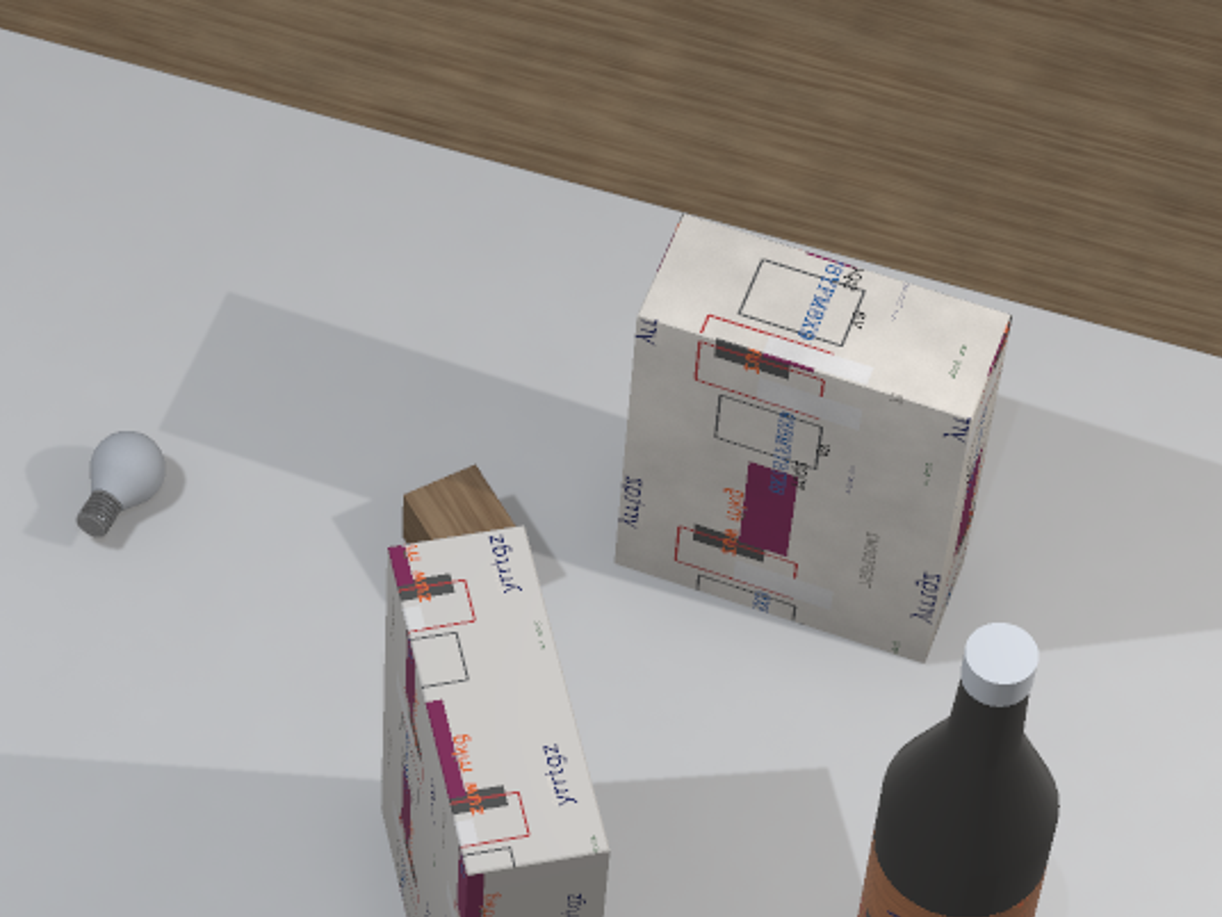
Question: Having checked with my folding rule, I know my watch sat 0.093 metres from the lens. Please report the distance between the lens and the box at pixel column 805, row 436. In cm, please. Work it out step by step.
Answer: Physical span ≈ 16.7 cm
Endpoints: (632, 385), (976, 491)
Span in pixels = √((976 − 632)² + (491 − 385)²) = 360 px
Focal length ≈ 4920 px
Distance from the camera = focal length × physical span / span in pixels = 4920 × 16.7 / 360 = 228.2 cm
